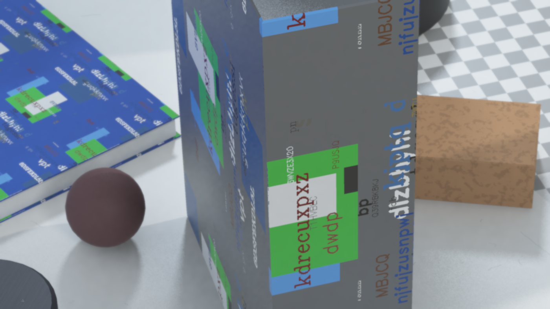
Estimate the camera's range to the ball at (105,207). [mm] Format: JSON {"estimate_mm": 921}
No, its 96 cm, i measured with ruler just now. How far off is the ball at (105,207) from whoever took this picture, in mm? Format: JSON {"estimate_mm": 960}
